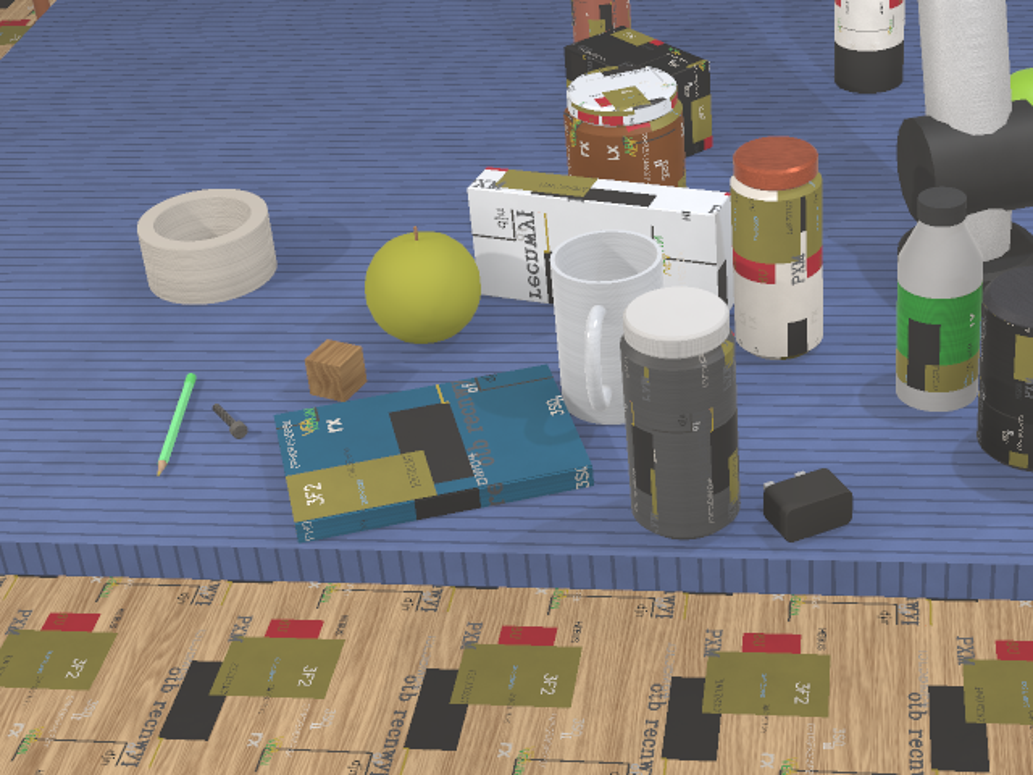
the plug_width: 51 millimeters.
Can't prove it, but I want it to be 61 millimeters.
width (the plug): 51 millimeters.
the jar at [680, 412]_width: 65 millimeters.
